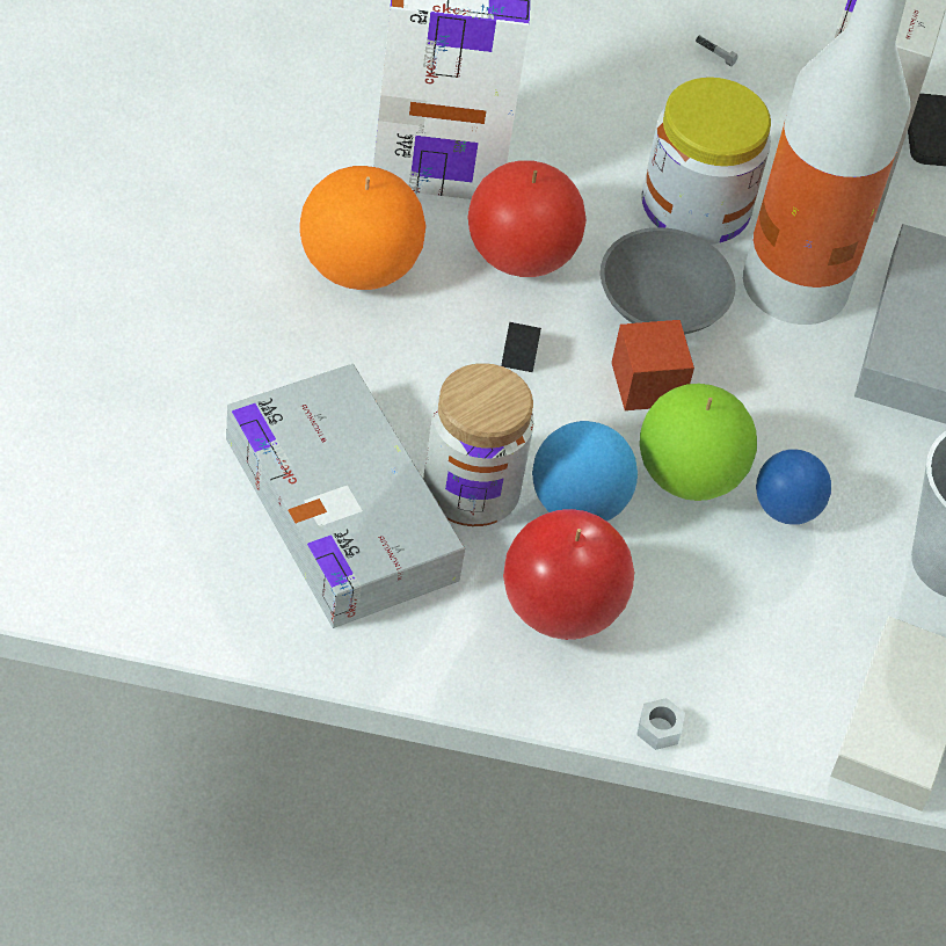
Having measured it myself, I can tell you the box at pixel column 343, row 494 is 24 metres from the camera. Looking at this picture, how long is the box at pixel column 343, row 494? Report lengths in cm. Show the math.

24 metres can't be right, so I'll go by the picture.
Depth ≈ 165.2 cm
Endpoints: (284, 386), (406, 601)
Apparent size = √((406 − 284)² + (601 − 386)²) = 247 px
Focal length ≈ 2650 px
Physical size = depth × apparent size ÷ focal length = 165.2 × 247 ÷ 2650 = 15.4 cm
